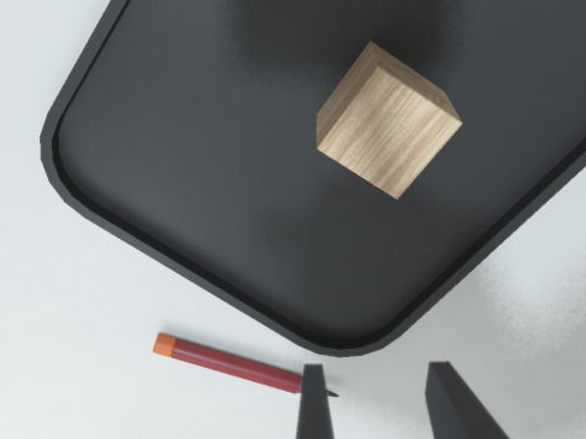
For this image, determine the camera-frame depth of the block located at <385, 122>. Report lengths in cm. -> Roughly 28cm.
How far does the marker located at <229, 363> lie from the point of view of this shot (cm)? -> 41cm.
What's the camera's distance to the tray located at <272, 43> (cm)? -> About 31cm.
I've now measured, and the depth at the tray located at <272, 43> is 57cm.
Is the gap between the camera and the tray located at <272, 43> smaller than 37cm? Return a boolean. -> False
